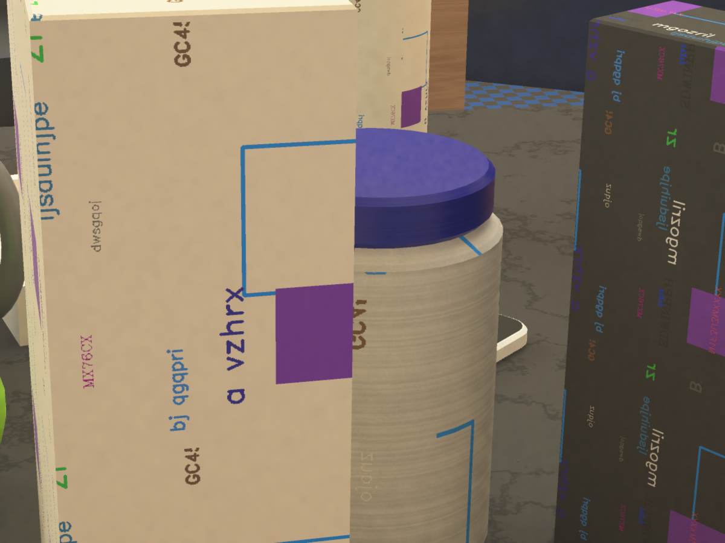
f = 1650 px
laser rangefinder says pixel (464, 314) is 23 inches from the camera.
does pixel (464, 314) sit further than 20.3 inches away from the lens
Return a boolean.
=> True
